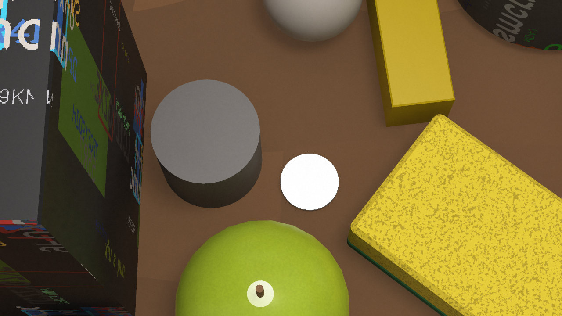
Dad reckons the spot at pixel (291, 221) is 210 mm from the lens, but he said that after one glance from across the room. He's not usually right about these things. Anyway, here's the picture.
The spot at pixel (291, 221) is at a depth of 405 mm.
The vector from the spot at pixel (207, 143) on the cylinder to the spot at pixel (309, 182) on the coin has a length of 51 mm.
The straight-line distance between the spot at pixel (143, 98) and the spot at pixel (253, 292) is 108 mm.
